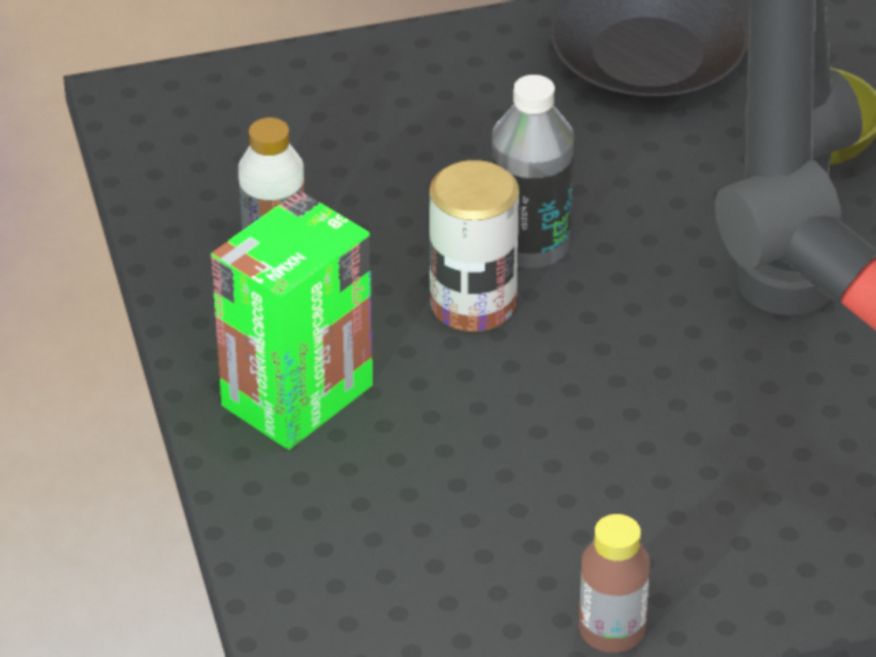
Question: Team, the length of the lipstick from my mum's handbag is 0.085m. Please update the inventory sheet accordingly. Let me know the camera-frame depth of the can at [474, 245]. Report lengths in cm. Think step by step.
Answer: Real size ≈ 13.2 cm
Edges: (474, 160), (474, 330)
Size in the image = 330 - 160 = 170 px
Focal length ≈ 3090 px
Distance from the camera = focal length × real size / size in the image = 3090 × 13.2 / 170 = 239.9 cm
